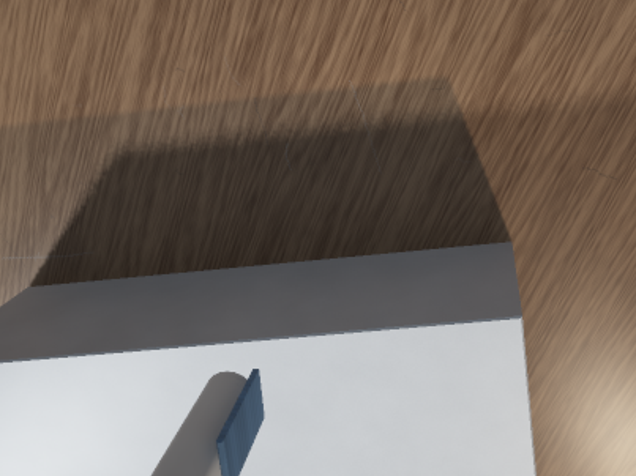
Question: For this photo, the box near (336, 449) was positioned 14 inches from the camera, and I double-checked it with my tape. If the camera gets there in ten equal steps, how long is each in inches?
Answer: 1.4 inches.

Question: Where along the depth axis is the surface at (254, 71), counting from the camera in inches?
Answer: Approximately 14.9 inches.

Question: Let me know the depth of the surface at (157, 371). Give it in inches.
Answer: Approximately 14.1 inches.

